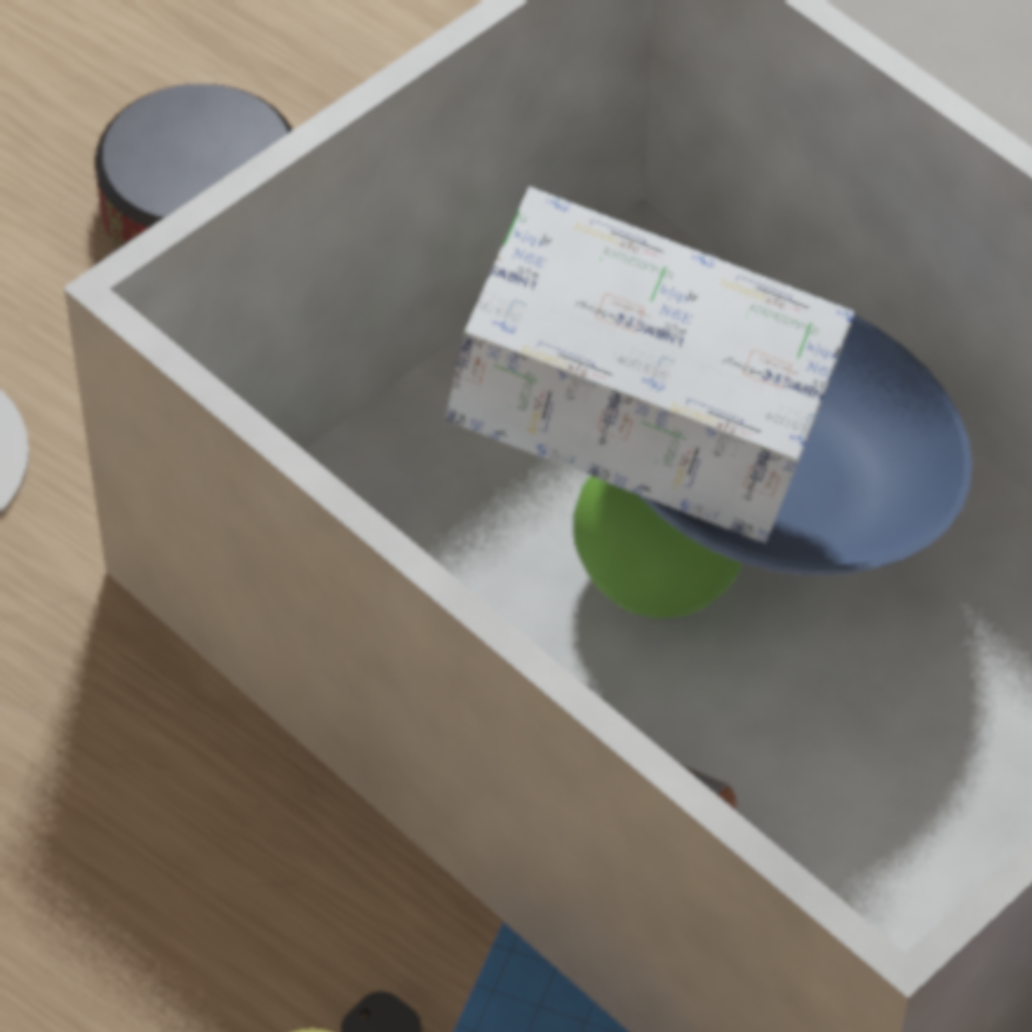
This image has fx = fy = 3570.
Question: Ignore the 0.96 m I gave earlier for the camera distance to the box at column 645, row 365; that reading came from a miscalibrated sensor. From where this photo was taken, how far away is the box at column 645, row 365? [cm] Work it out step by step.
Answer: Actual size ≈ 12.3 cm
Opposite edges: (479, 300), (809, 427)
Size in pixels = √((809 − 479)² + (427 − 300)²) = 354 px
Depth = focal length × actual size ÷ size in pixels = 3570 × 12.3 ÷ 354 = 124.0 cm
